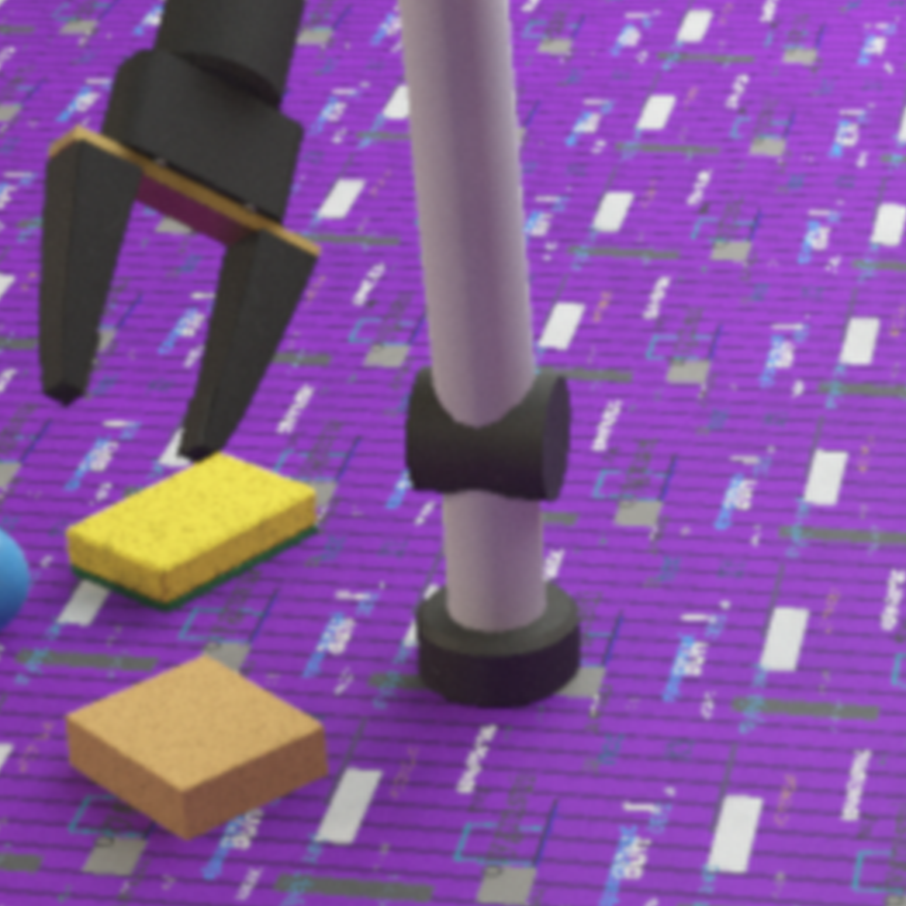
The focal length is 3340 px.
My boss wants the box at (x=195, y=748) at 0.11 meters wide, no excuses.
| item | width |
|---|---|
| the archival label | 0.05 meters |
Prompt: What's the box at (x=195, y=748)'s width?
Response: 0.09 meters

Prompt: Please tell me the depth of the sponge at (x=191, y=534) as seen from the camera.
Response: 1.66 meters

